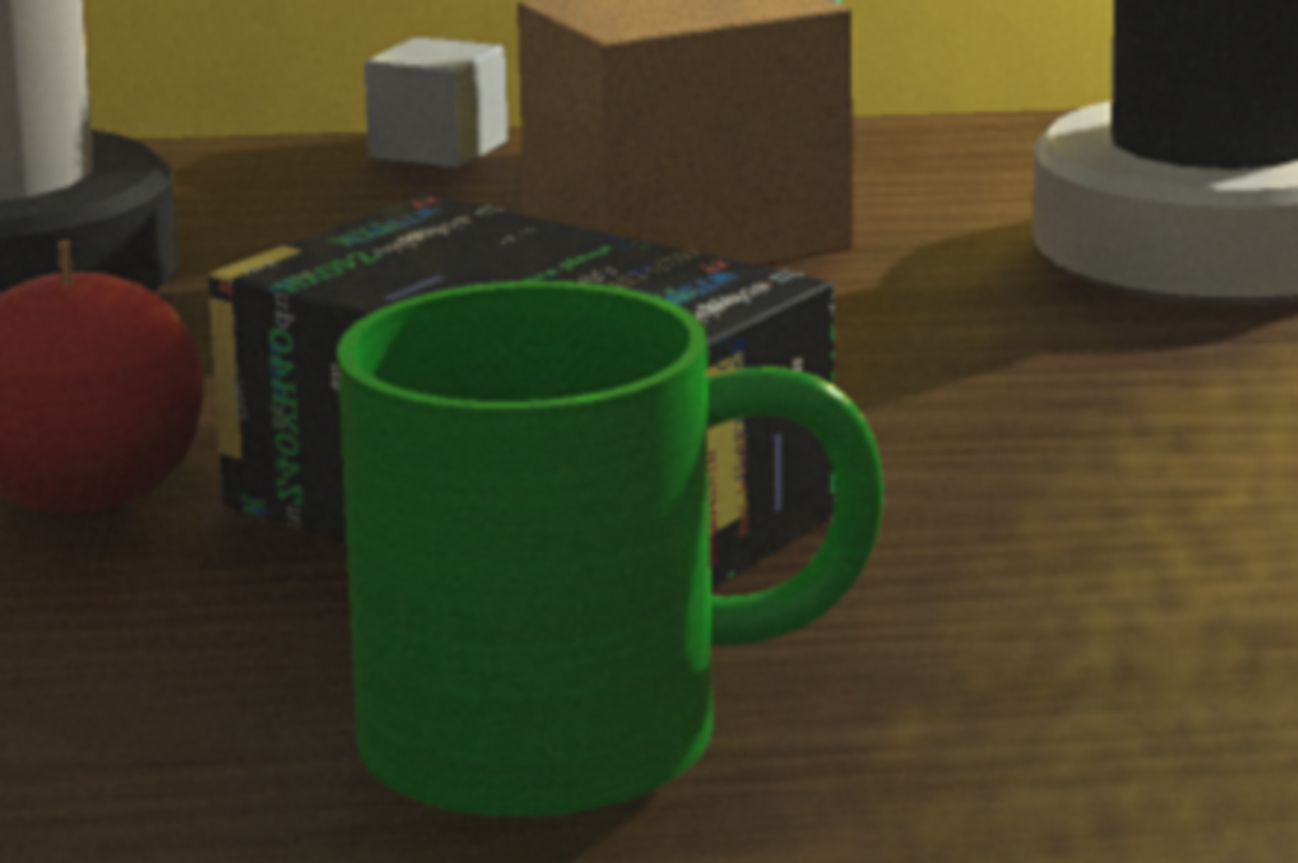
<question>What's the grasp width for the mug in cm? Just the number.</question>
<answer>10.7</answer>
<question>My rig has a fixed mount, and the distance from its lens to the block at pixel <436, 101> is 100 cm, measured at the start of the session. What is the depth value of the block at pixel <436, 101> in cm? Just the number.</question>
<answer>100</answer>
